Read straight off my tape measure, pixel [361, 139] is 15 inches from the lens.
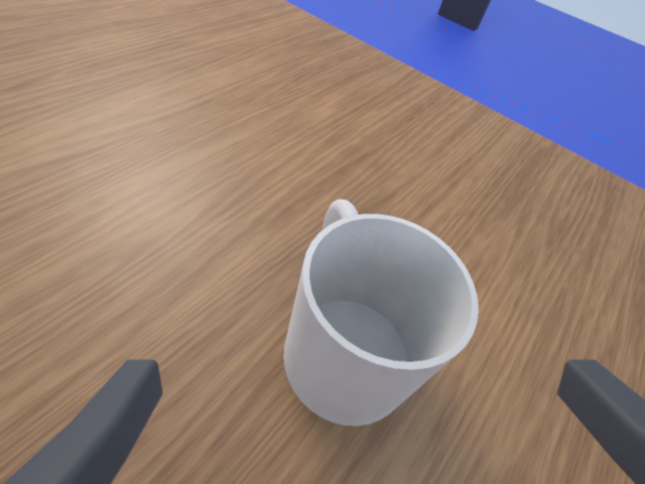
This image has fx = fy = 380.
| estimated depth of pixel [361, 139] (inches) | 15 |
